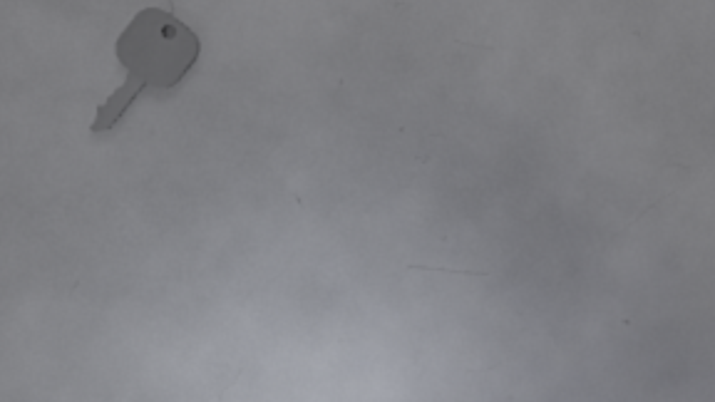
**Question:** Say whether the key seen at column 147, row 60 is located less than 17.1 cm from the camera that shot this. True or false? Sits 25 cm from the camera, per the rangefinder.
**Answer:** false

